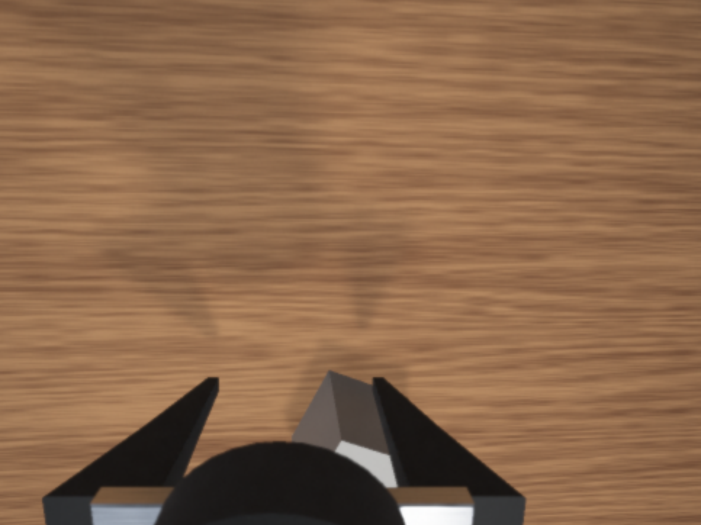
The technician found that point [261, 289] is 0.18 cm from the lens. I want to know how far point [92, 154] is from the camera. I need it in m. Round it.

0.14 meters

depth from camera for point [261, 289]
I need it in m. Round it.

I think there's been a mix-up: it looks like 0.18 meters, not 0.18 cm.

